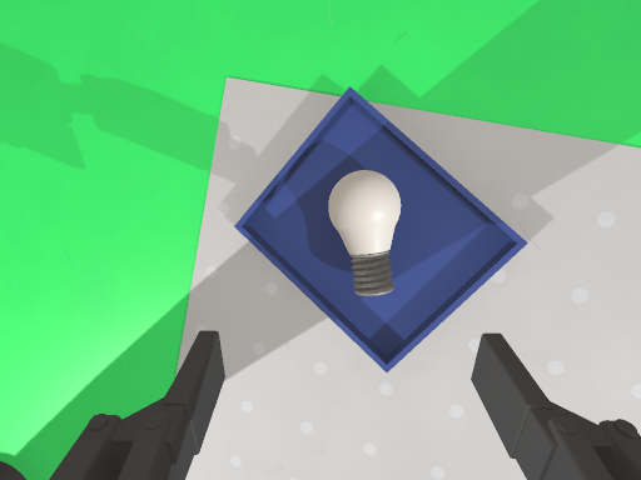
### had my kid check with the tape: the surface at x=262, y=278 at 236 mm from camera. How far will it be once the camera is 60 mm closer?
Going by the figure you gave, it's 176 mm.

